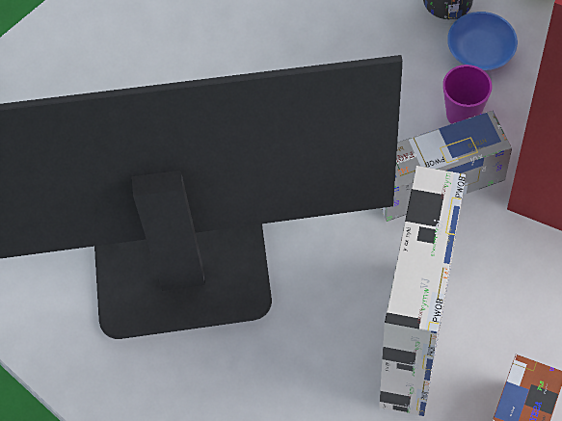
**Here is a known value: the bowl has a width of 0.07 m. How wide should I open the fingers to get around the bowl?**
0.07 m

